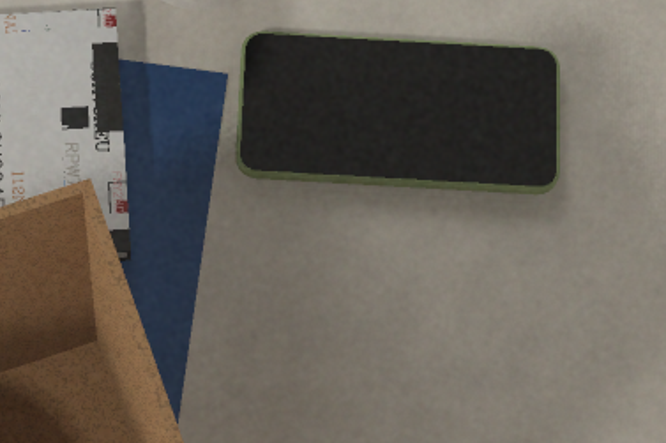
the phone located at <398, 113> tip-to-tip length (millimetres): 158
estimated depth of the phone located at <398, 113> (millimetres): 1080
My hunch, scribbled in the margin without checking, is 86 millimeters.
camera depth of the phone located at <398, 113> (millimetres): 1080
